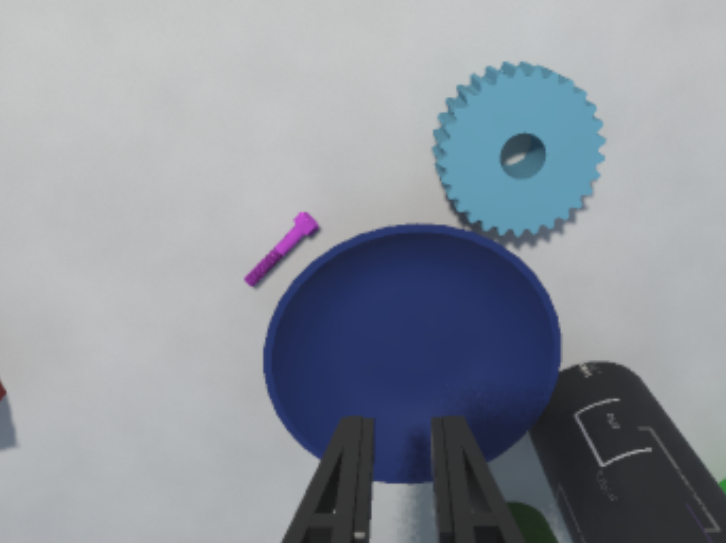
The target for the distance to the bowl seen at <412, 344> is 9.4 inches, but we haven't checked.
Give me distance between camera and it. 10.7 inches
